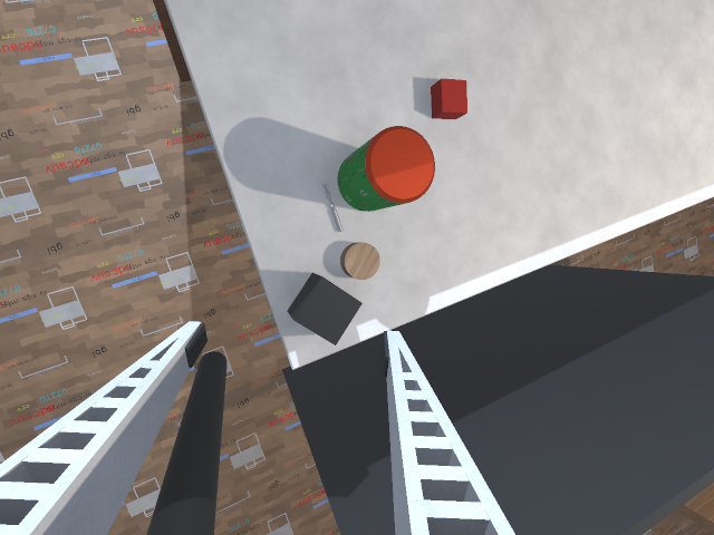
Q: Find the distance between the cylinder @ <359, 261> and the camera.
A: The camera depth at the cylinder @ <359, 261> is 17.6 in.
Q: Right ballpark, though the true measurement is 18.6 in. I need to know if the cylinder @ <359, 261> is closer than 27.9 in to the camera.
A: Yep
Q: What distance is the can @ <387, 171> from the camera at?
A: The camera is separated from the can @ <387, 171> by 14.8 in.
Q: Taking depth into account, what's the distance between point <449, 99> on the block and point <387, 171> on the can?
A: The distance from point <449, 99> on the block to point <387, 171> on the can is 7.5 in.
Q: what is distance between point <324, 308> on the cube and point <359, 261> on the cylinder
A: The vector from point <324, 308> on the cube to point <359, 261> on the cylinder has a length of 3.3 in.
